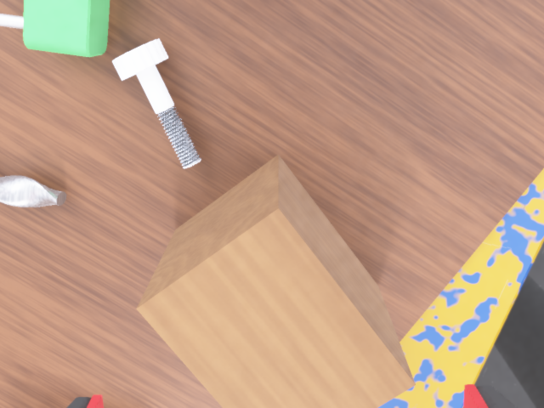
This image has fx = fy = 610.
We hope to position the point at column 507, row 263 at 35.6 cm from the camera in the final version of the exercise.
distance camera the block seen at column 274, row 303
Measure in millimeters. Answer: 181
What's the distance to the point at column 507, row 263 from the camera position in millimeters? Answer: 257
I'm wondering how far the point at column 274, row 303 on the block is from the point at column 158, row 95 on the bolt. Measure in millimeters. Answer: 91
